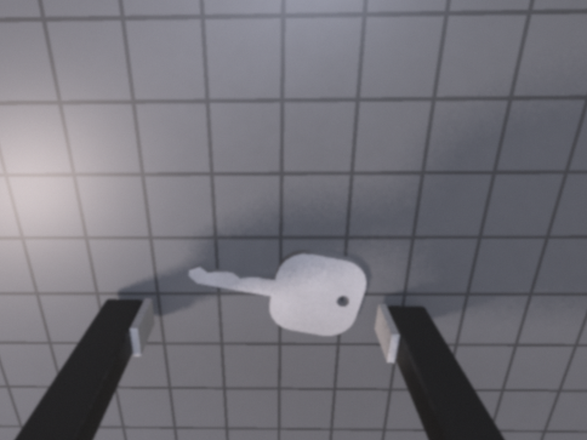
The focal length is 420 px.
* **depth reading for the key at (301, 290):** 12.9 cm
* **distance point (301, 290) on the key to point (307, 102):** 5.5 cm
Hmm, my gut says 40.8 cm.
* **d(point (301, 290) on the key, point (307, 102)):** 5.5 cm
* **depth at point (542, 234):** 12.9 cm
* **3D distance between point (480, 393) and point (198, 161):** 12.6 cm
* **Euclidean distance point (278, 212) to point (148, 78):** 5 cm
